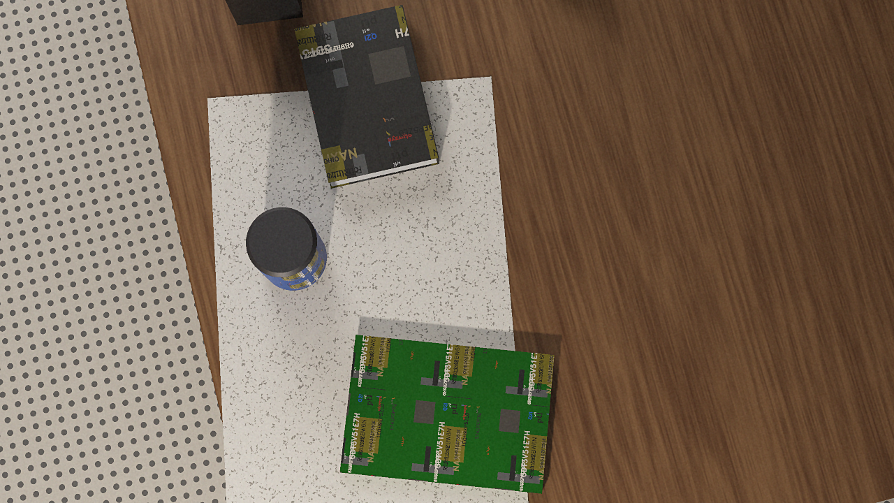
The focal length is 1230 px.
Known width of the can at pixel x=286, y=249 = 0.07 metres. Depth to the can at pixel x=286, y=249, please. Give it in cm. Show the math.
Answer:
True span ~ 7.0 cm (your figure)
Edge pixels: (262, 273), (312, 223)
Span in the image = sqrt((312 - 262)**2 + (273 - 223)**2) = 71 px
Distance from the camera = focal length * true span / span in the image = 1230 * 7.0 / 71 = 121.3 cm
